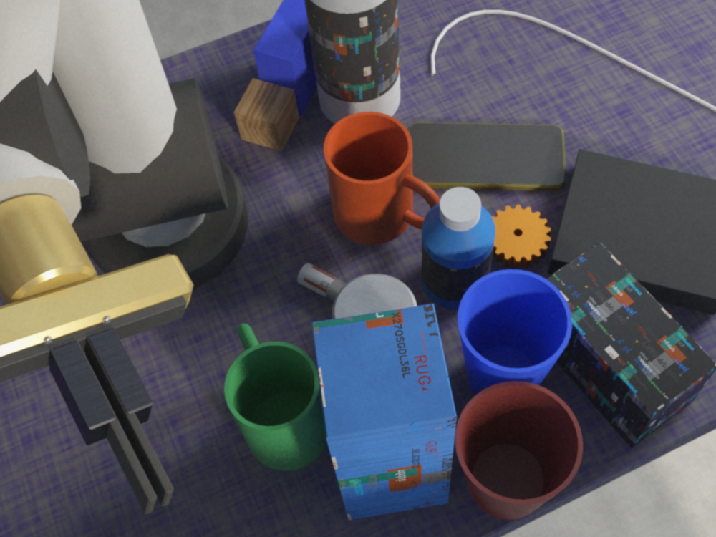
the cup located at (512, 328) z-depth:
72.7 cm
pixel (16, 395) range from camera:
75.9 cm
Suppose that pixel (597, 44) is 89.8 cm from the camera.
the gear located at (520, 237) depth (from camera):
78.5 cm
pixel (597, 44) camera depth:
89.8 cm
